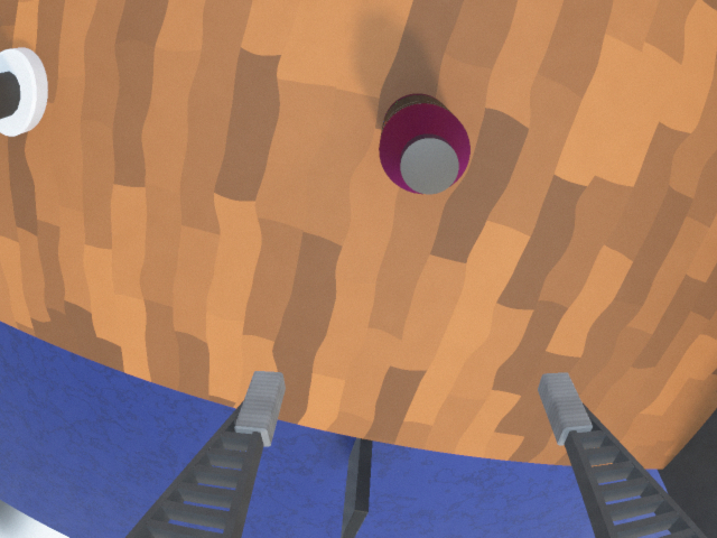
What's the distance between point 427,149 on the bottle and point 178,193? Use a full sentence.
As the crow flies, point 427,149 on the bottle to point 178,193 is 25.2 cm.
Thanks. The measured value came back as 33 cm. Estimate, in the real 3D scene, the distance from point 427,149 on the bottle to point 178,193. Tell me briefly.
Straight-line distance, point 427,149 on the bottle to point 178,193: 33 cm.
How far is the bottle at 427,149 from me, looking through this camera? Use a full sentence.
The bottle at 427,149 has a depth from the camera of 27.2 cm.
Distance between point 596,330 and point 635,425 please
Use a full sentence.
The direct distance between point 596,330 and point 635,425 works out to 26.8 cm.
